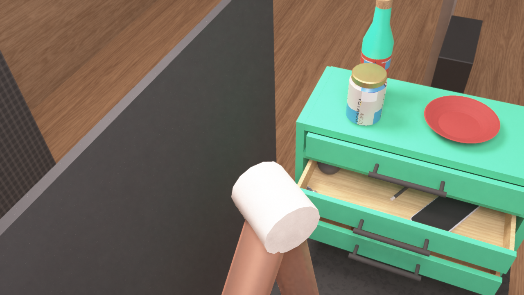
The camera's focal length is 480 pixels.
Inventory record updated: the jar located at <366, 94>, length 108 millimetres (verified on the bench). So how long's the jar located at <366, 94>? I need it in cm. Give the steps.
Physical size = 10.8 cm (from the question)
So the length is 10.8 cm.
